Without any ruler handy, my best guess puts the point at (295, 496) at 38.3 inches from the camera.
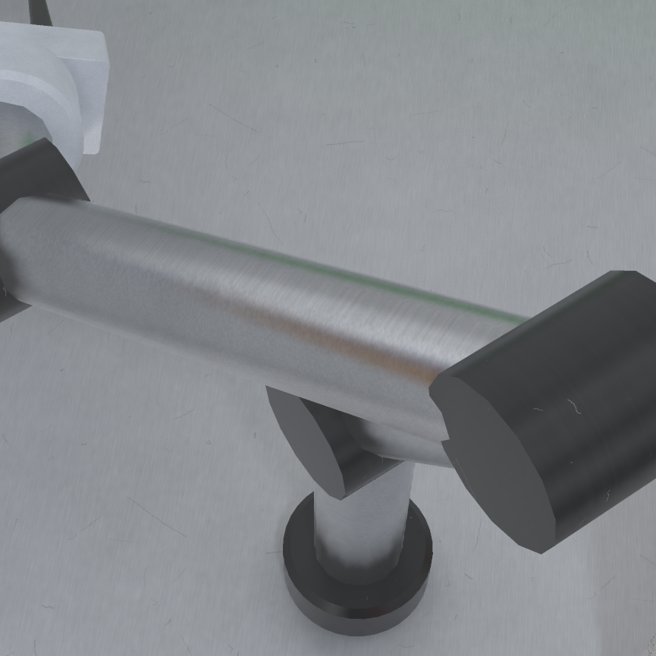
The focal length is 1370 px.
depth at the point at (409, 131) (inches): 34.6
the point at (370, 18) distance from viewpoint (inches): 36.5
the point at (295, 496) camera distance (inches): 29.4
